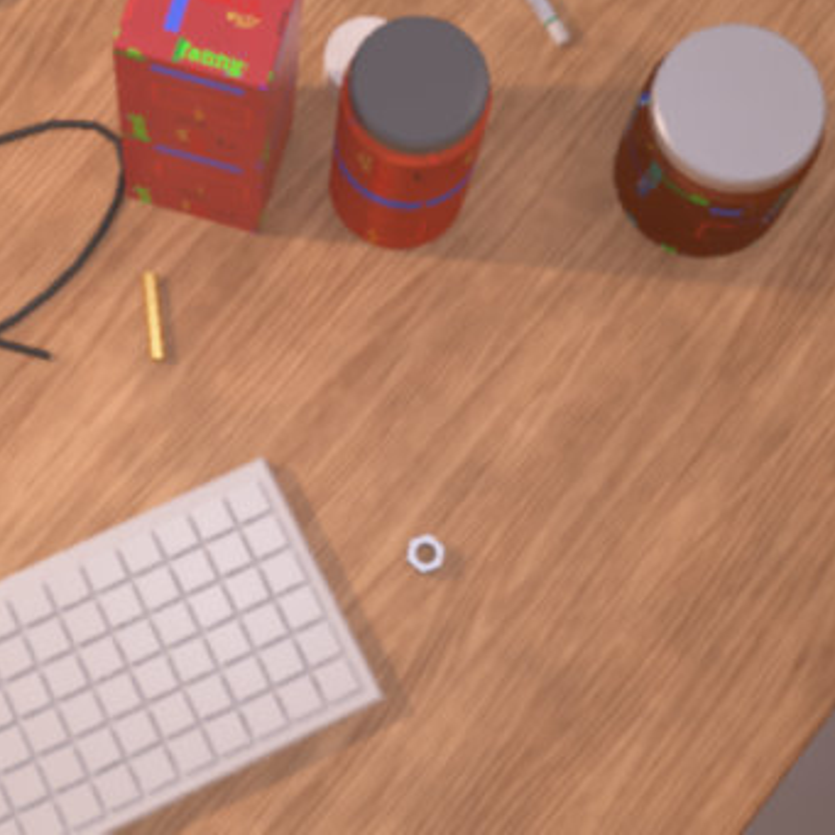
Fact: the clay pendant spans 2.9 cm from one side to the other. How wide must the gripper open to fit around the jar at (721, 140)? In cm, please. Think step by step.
Depth ≈ 120.2 cm
Edge pixels: (636, 99), (803, 182)
Span in the image = √((803 − 636)² + (182 − 99)²) = 186 px
Focal length ≈ 2550 px
Physical span = depth × span in the image ÷ focal length = 120.2 × 186 ÷ 2550 = 8.8 cm
